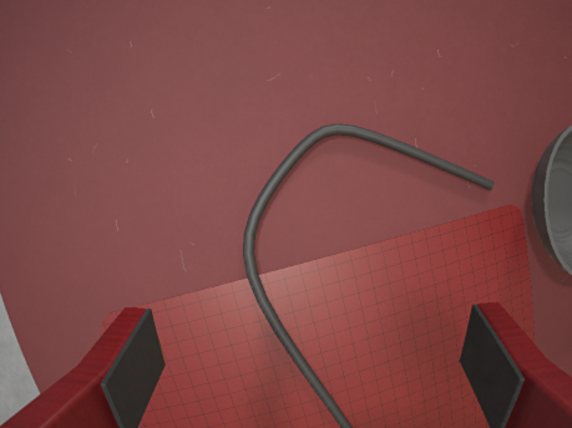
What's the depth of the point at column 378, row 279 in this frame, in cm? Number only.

22.9

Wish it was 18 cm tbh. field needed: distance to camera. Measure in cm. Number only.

22.9

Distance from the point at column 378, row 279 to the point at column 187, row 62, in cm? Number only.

17

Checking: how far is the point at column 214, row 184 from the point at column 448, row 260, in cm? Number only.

15

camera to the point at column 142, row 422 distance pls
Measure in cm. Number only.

21.2

